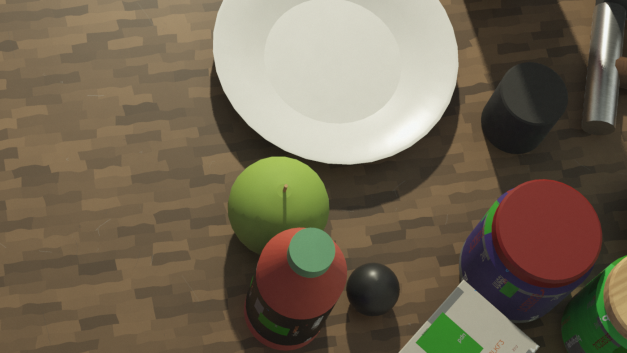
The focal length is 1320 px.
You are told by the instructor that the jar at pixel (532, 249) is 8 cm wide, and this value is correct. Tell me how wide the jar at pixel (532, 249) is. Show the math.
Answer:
Actual span = 8.0 cm, as given
So the width is 8.0 cm.
